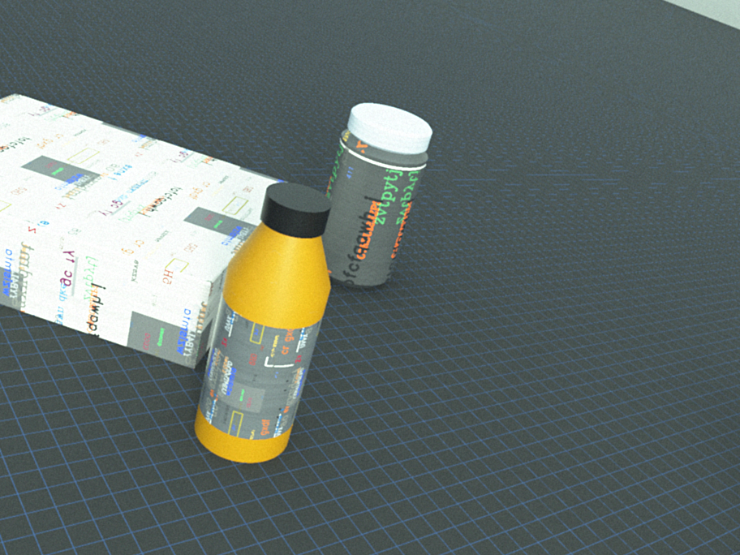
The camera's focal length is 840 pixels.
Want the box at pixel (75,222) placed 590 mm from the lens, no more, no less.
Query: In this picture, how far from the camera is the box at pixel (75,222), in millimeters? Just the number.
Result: 467
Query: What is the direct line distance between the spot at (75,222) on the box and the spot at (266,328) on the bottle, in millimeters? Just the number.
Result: 153
